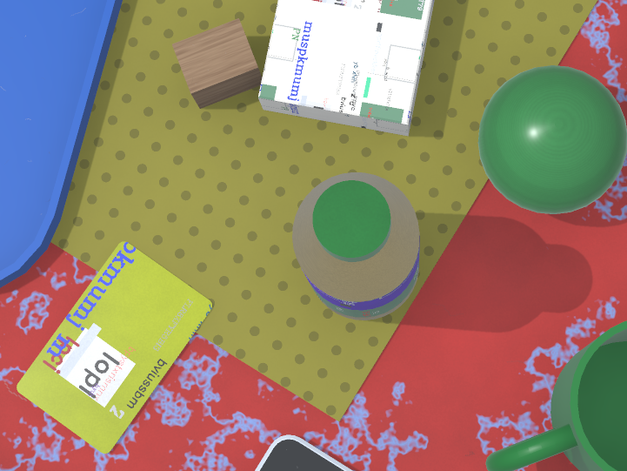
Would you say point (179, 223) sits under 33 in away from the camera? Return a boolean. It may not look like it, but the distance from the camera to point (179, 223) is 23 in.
True

